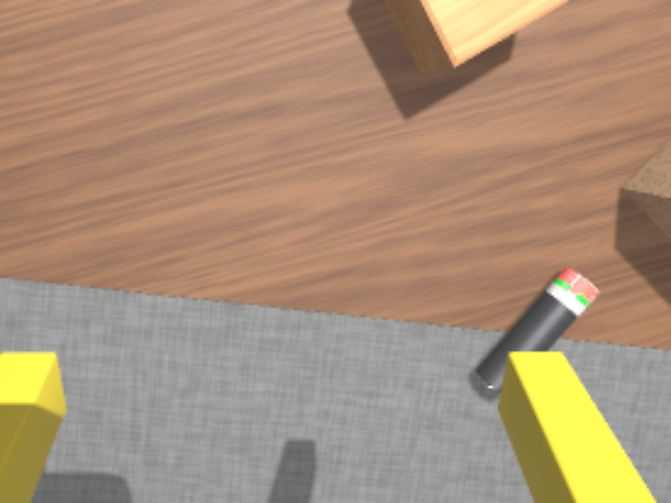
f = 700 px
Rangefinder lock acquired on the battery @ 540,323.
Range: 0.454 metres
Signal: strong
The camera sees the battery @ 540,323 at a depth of 0.454 metres.
